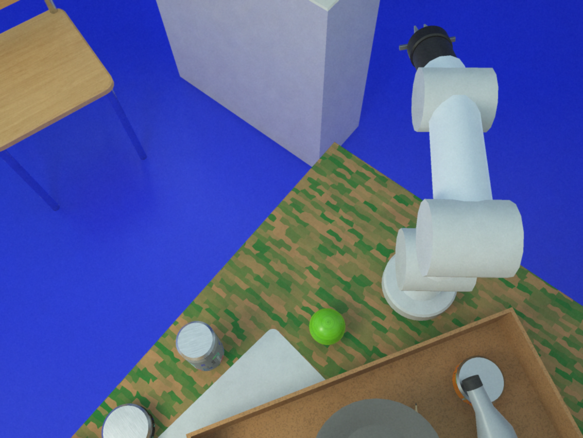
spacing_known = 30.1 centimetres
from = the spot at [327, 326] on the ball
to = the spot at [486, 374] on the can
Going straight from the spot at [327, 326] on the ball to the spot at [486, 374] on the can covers 30.1 centimetres.
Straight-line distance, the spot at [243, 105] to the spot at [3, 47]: 87.5 centimetres.
